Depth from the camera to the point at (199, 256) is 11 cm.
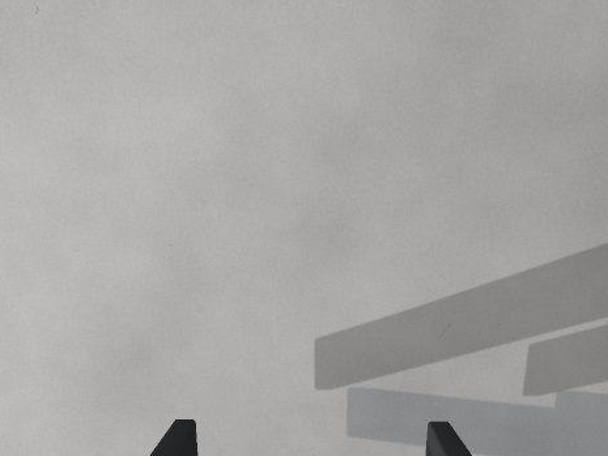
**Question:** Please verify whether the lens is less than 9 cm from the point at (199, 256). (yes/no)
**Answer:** No

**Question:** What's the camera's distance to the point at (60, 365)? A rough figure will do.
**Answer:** 12 cm

